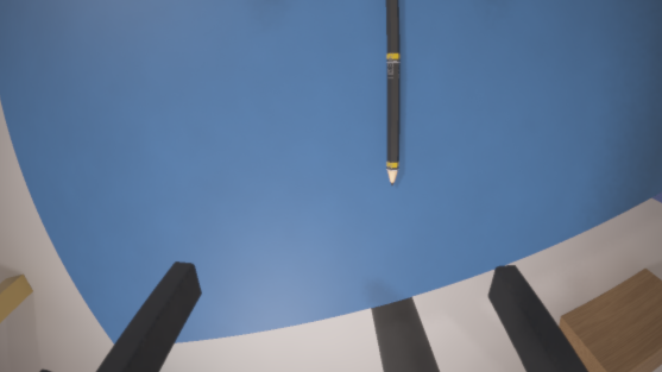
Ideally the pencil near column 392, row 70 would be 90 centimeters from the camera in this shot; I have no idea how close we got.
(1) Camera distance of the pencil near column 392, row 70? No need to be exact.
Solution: about 16 centimeters
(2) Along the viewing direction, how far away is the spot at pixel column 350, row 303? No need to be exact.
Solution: about 22 centimeters
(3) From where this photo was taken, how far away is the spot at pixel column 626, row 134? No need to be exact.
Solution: about 18 centimeters
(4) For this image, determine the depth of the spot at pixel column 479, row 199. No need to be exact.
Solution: about 19 centimeters
